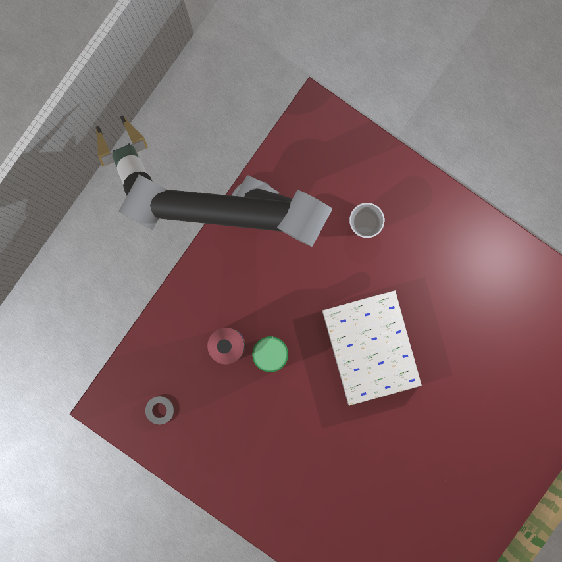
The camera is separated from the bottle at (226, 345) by 4.5 meters.
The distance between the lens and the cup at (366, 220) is 4.81 meters.
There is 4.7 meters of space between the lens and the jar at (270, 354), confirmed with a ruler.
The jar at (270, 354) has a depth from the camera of 4.7 meters.
